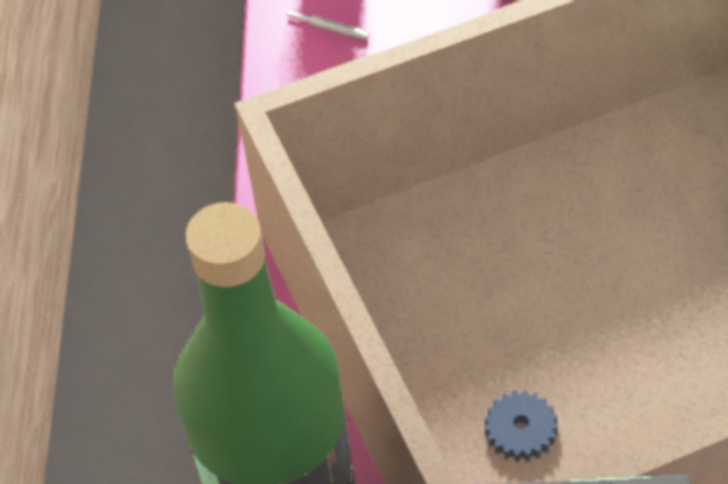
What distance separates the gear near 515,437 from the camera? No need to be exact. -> 101 cm from the camera.
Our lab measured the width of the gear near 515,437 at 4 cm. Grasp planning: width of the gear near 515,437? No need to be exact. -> 4 cm wide.
